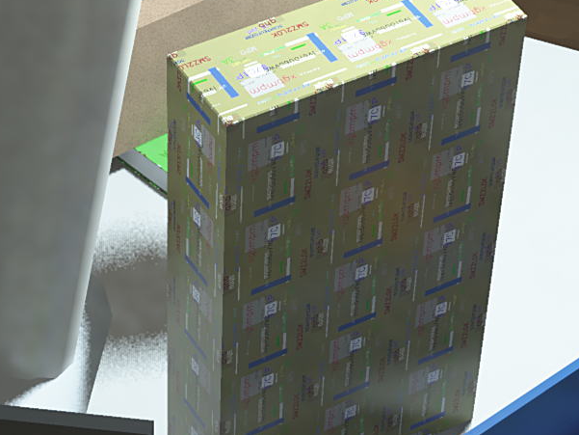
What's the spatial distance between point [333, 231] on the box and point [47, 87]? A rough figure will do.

Approximately 26cm

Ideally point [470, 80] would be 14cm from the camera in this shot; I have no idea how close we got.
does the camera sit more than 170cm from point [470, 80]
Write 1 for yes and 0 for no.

0

